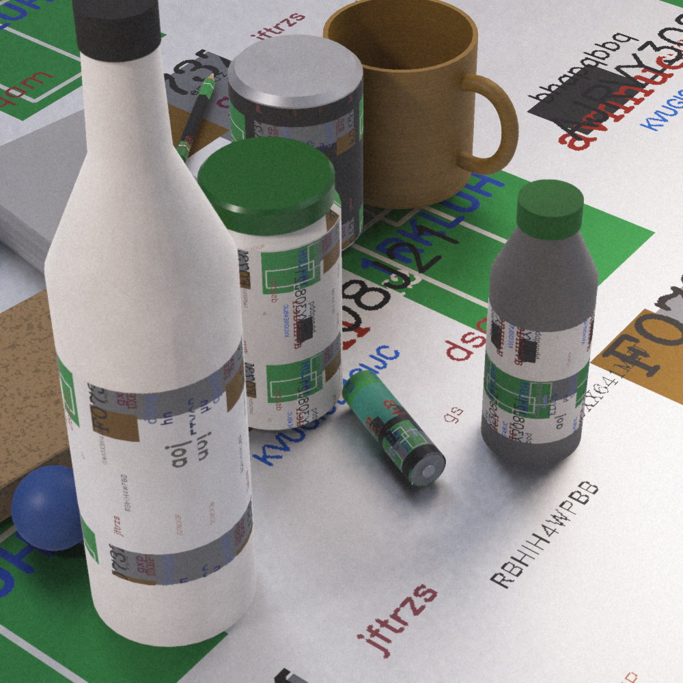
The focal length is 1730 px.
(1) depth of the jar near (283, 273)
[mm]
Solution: 808 millimeters
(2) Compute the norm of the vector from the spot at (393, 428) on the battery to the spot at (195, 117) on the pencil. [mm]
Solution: 326 millimeters
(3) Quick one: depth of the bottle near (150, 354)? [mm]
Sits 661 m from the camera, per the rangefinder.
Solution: It looks closer to 661 millimeters, so I'd double-check that 661 m.
